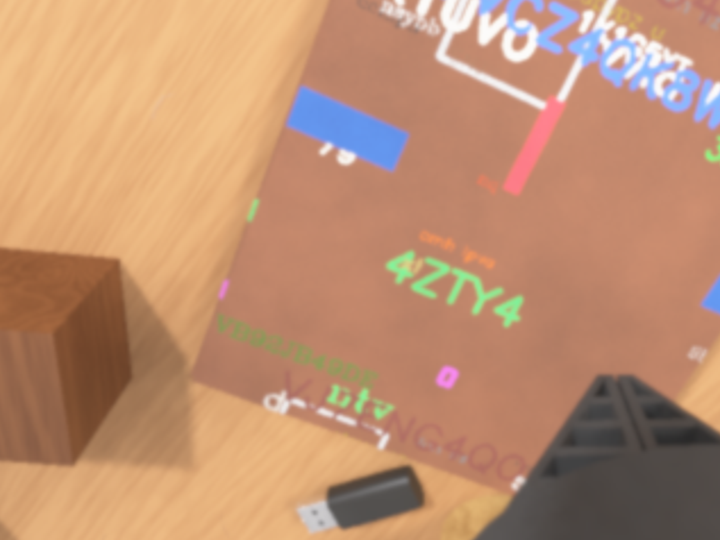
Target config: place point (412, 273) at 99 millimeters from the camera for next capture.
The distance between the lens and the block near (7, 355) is 237 millimeters.
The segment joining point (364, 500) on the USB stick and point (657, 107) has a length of 164 millimeters.
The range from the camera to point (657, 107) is 215 millimeters.
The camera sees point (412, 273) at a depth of 249 millimeters.
